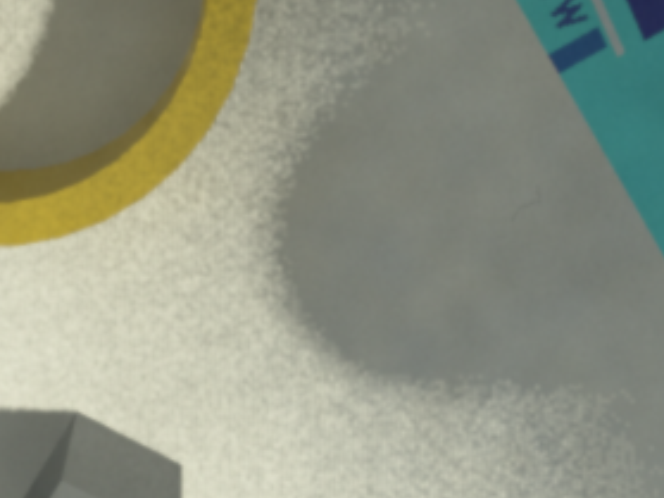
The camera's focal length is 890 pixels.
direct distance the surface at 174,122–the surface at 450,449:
3.9 in
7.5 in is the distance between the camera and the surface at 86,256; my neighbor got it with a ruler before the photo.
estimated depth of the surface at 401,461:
8.6 in
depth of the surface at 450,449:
8.7 in
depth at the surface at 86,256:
7.5 in
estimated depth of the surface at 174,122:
6.2 in
